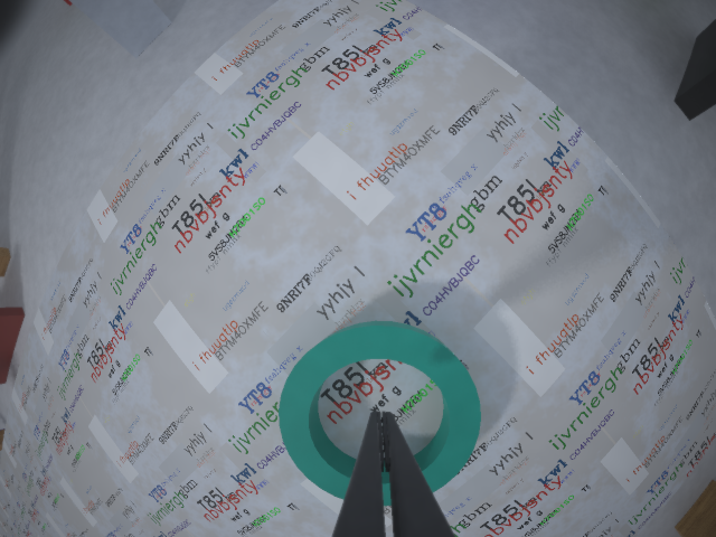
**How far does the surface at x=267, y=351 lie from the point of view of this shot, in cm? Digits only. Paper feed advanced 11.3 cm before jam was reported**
19.2

